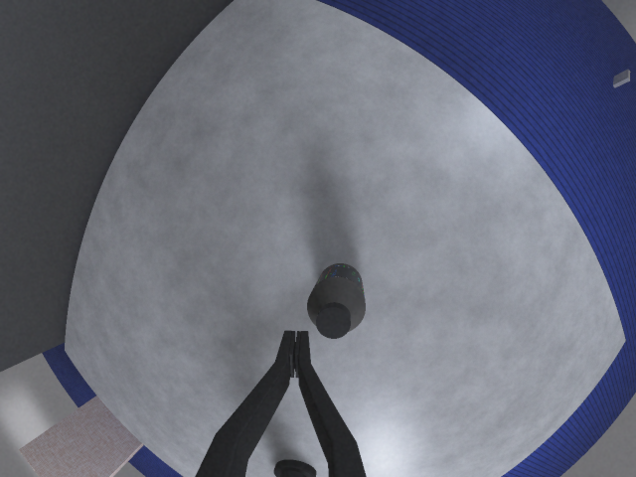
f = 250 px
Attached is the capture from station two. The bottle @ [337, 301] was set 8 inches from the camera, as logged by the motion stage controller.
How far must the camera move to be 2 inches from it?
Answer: 6 inches.
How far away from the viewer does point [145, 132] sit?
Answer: ~12.8 inches.
